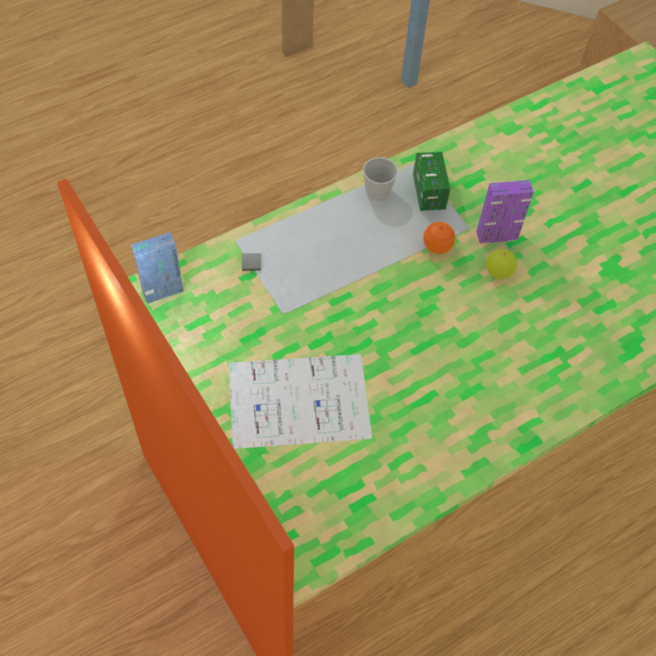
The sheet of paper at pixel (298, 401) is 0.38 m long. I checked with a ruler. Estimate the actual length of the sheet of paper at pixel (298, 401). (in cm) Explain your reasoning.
Physical span = 38.0 cm (from the question)
So the length is 38.0 cm.
